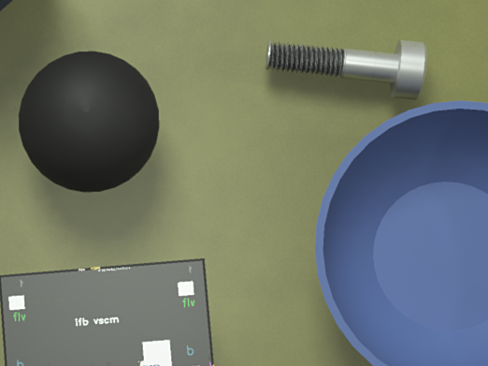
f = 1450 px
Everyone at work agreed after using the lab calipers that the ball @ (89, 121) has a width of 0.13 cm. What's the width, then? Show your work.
0.13 cm can't be right, so I'll go by the picture.
Depth ≈ 54.6 cm
Edge pixels: (19, 122), (158, 122)
Size in pixels = 158 − 19 = 139 px
True size = depth × size in pixels / focal length = 54.6 × 139 / 1450 = 5.2 cm
